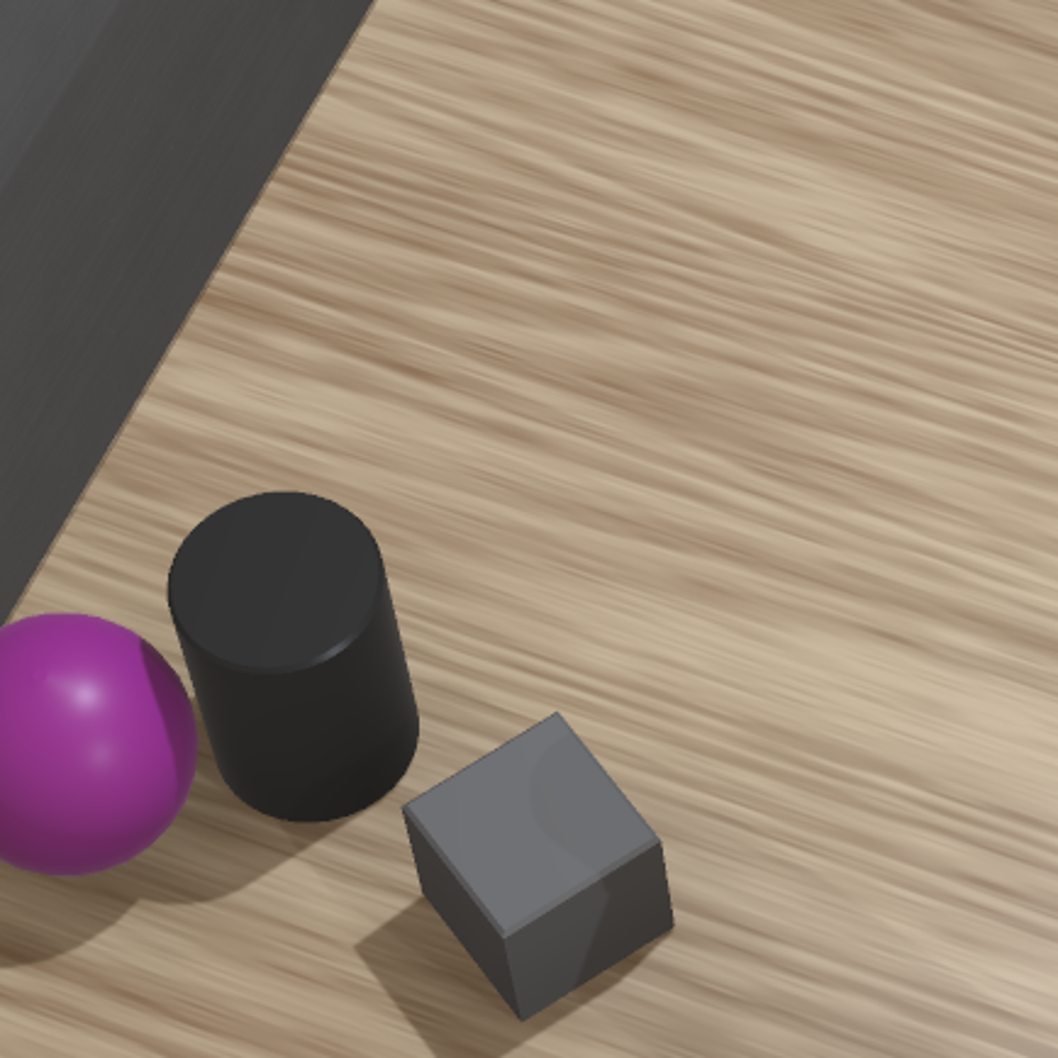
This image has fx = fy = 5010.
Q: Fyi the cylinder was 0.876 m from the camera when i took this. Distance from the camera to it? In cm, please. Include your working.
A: Depth = 87.6 cm, as given
Answer: 87.6 cm
